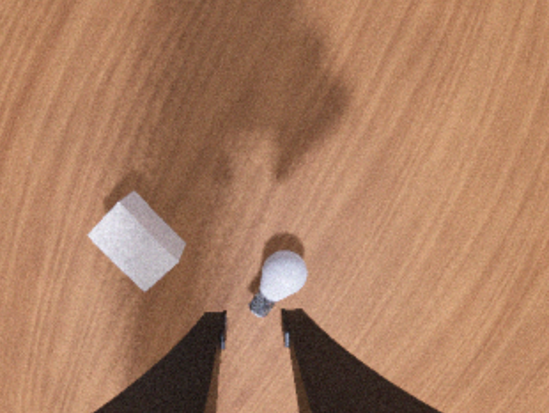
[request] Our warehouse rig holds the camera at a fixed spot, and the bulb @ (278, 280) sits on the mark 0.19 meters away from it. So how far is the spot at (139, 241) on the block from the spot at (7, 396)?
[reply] 0.24 meters.
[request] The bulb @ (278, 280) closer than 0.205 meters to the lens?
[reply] Yes.
